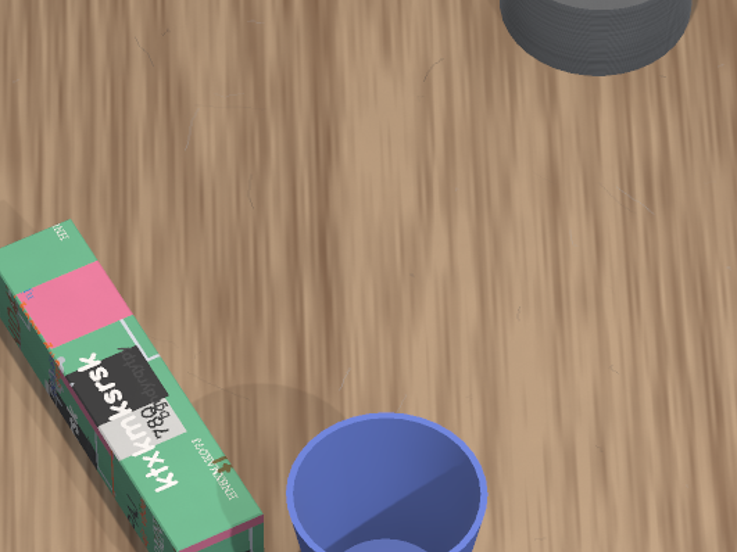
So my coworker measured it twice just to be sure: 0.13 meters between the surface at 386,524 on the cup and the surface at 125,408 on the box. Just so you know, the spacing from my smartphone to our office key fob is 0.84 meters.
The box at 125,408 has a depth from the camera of 2.66 meters.
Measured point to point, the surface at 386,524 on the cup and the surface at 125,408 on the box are 0.13 meters apart.
